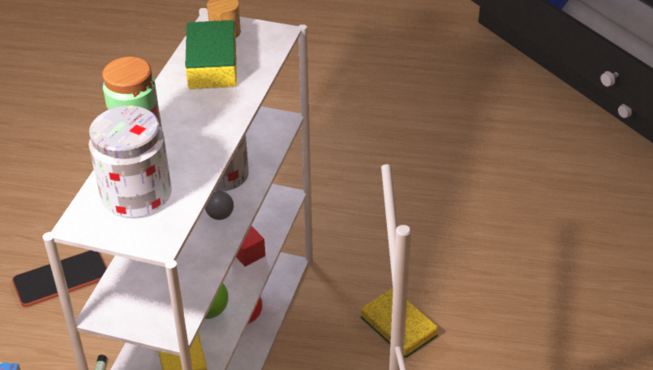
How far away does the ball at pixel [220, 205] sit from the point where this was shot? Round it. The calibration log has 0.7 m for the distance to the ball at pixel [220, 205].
The camera is 0.7 m from the ball at pixel [220, 205].
